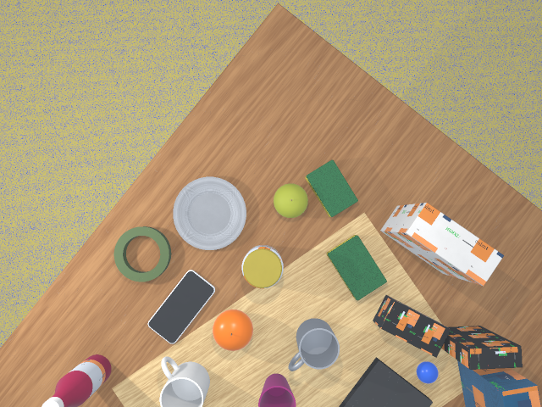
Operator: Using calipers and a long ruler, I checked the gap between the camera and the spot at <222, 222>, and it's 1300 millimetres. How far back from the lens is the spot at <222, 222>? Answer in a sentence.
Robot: Measured from the camera, the spot at <222, 222> is 1300 millimetres away.
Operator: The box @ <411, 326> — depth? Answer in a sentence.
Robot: Seen from the camera, the box @ <411, 326> lies at a depth of 1205 millimetres.
